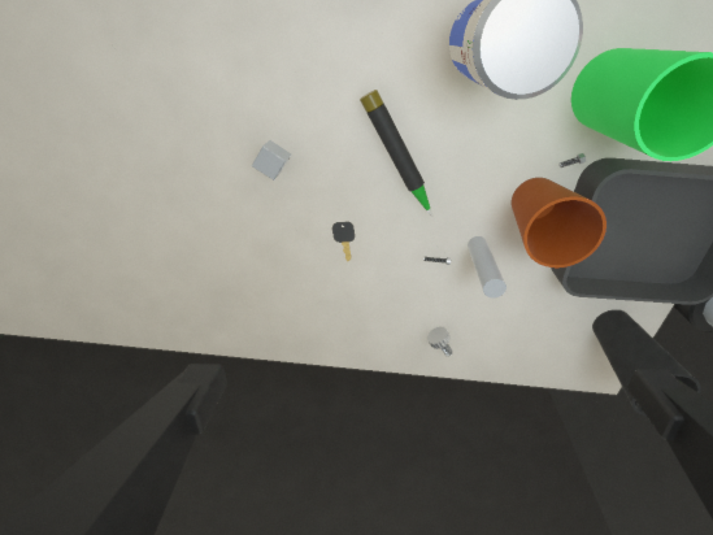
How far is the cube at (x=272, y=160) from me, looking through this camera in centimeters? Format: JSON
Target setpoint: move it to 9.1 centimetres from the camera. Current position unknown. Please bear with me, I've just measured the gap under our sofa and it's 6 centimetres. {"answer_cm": 35.9}
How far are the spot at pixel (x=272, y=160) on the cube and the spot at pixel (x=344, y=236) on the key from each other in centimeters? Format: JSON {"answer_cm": 11.7}
